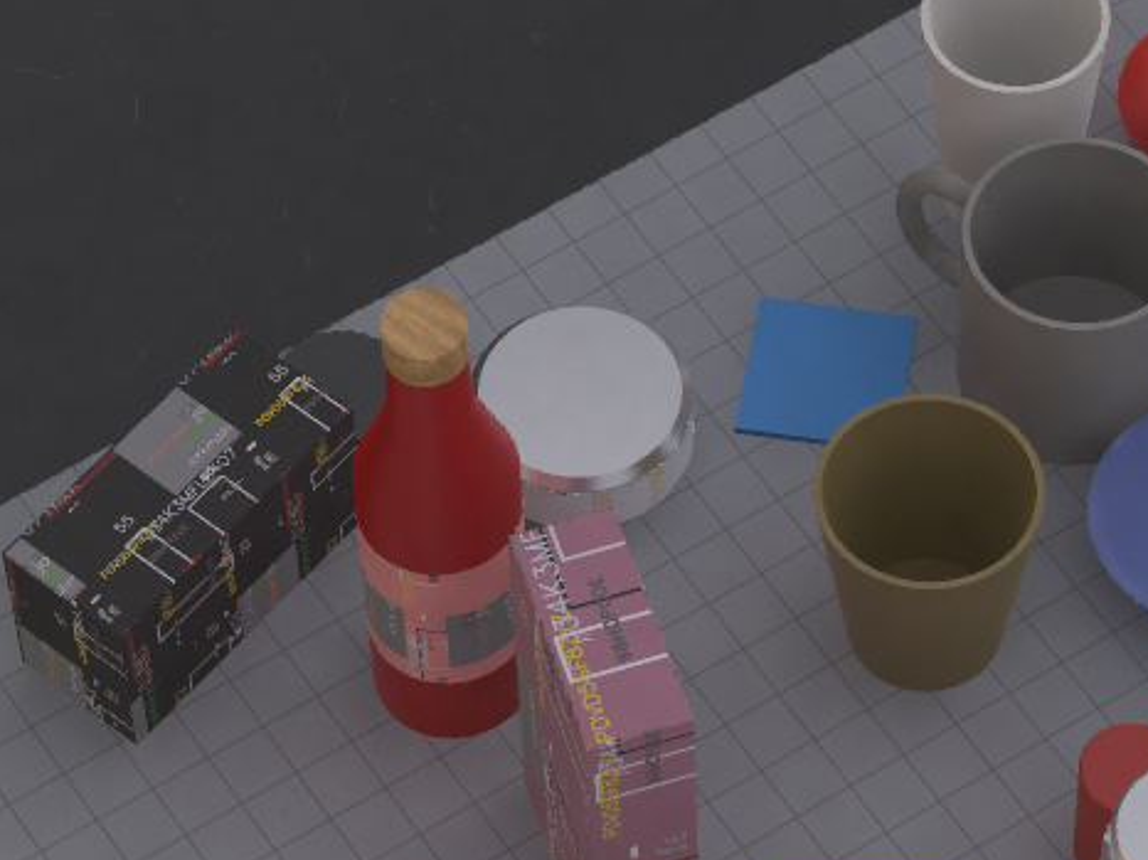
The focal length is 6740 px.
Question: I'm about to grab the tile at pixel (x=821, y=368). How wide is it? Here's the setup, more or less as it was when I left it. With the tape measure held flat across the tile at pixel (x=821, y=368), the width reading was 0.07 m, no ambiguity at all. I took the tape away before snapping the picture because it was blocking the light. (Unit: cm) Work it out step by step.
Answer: Actual size ≈ 7.0 cm (as stated)
There's nothing to calculate: the width is 7.0 cm.
